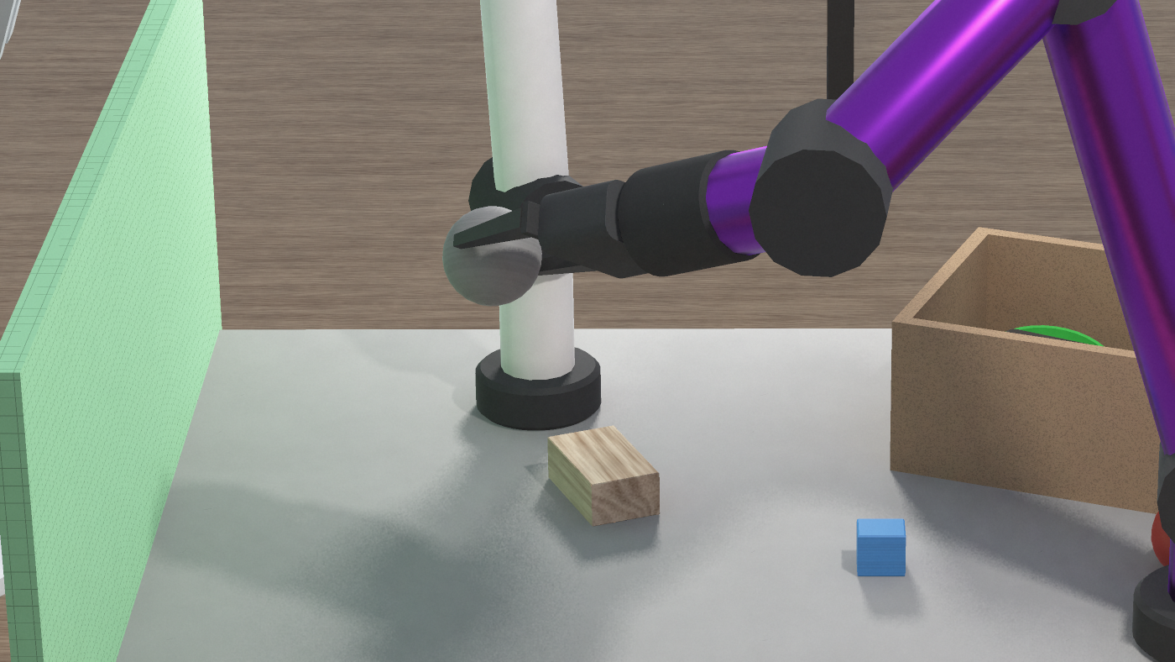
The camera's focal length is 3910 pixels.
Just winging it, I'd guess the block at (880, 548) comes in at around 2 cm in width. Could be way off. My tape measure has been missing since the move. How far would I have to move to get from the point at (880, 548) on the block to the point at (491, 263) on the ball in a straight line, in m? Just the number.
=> 0.36
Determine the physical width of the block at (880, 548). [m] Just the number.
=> 0.03
